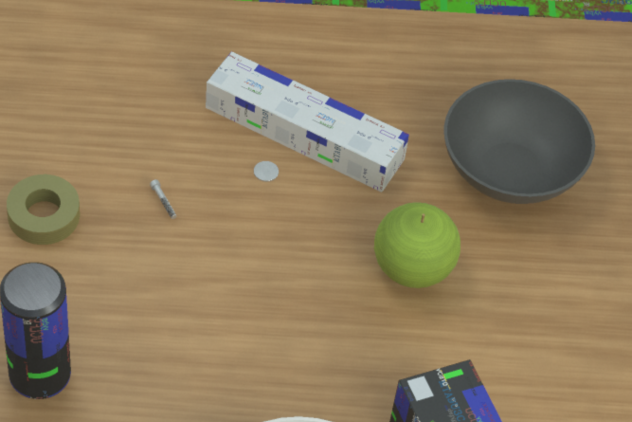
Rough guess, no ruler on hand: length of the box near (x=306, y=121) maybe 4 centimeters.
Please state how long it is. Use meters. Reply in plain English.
I make the box near (x=306, y=121) about 0.2m.
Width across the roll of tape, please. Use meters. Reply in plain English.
Roughly 0.06m.
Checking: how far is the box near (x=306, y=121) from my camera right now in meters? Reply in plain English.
Maybe 1.66m.
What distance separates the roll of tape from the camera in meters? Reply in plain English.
The depth is 1.61m.
